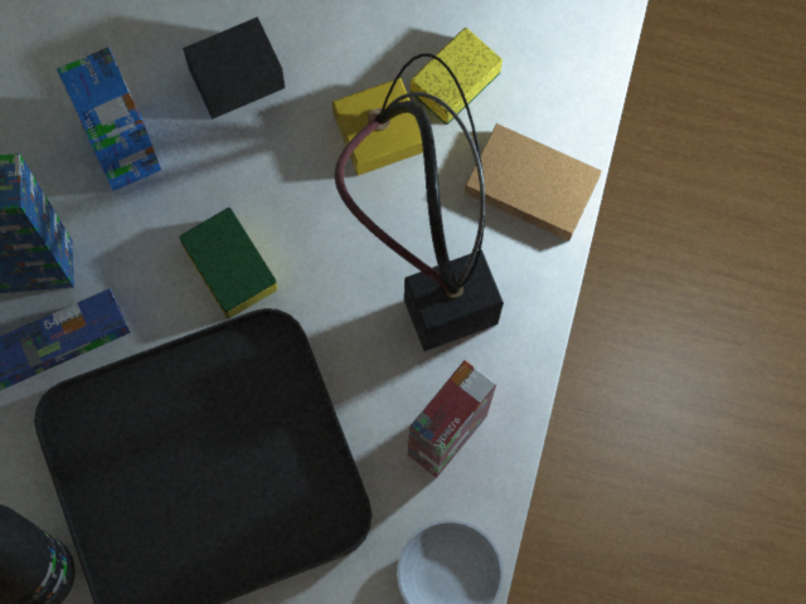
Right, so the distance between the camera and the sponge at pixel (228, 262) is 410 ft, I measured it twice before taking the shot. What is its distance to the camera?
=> Roughly 6.4 ft. The 410 ft figure must have the wrong number or unit.
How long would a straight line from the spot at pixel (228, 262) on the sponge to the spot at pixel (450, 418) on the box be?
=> They're about 1.1 ft apart.
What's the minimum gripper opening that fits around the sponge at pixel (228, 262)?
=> Close to 0.2 ft.
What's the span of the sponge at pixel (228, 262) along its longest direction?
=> Estimated 0.4 ft.
